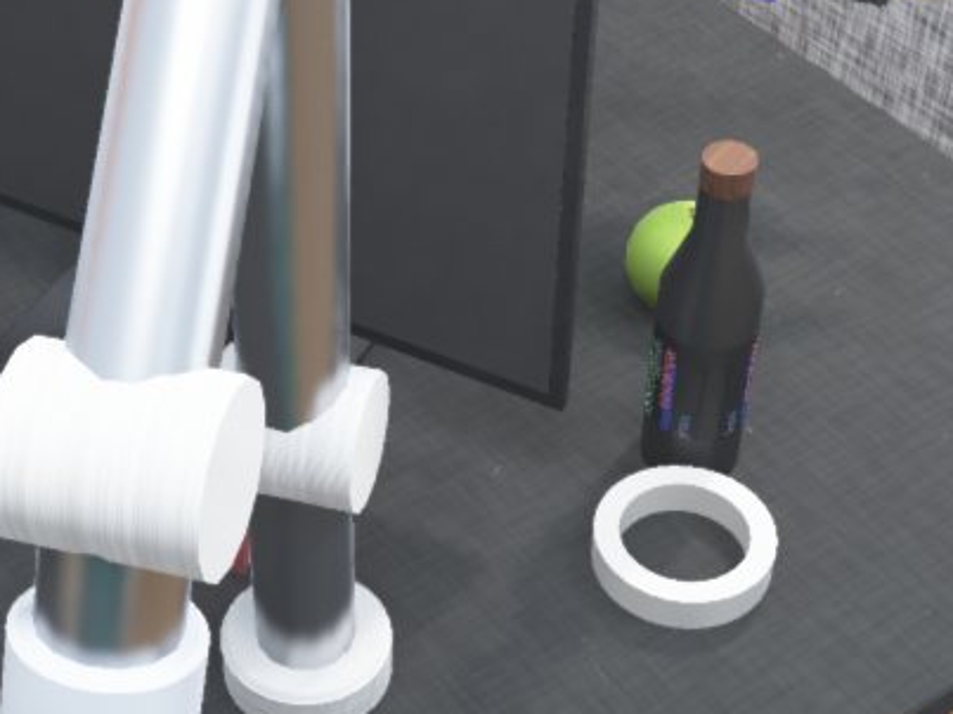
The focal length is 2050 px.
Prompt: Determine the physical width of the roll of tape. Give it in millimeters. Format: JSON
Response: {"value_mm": 104}

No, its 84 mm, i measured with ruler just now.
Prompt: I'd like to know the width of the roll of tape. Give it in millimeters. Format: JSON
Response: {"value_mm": 84}

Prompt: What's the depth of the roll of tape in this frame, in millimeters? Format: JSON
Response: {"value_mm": 938}

